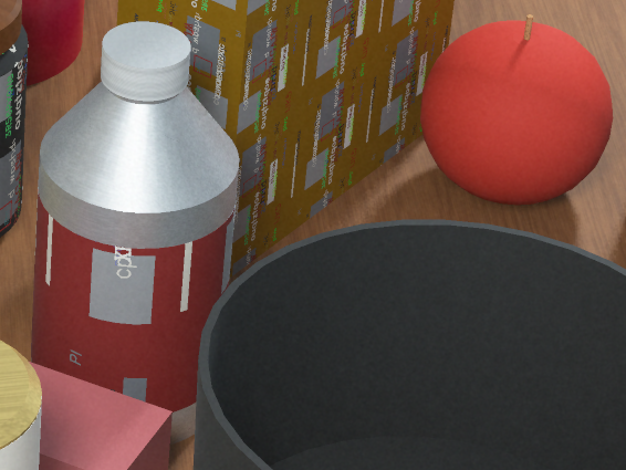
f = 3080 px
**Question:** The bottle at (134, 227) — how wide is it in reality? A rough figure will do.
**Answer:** about 7 centimetres

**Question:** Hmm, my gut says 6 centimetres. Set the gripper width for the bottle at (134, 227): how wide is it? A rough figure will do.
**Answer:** about 7 centimetres

